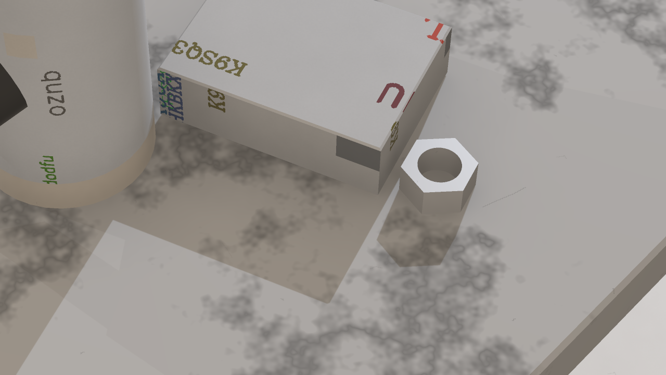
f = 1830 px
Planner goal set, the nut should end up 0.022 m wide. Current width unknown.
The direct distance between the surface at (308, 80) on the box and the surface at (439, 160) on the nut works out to 0.059 m.
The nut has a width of 0.029 m.
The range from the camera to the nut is 0.704 m.
